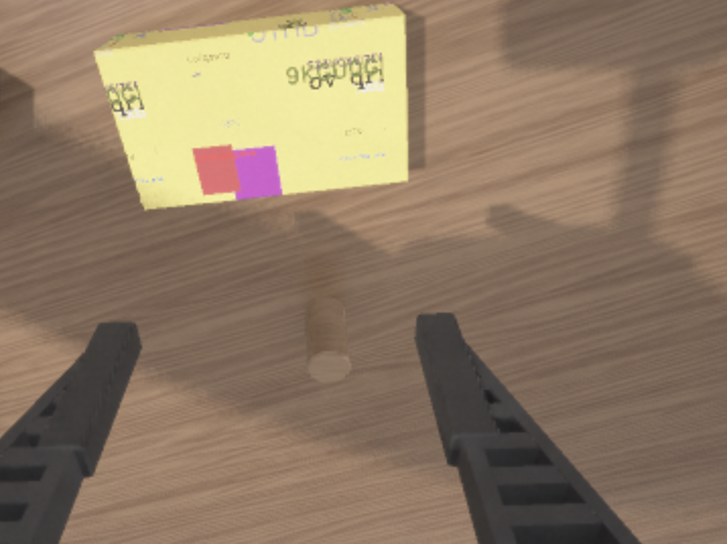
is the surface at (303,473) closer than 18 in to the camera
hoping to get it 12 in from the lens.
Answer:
yes
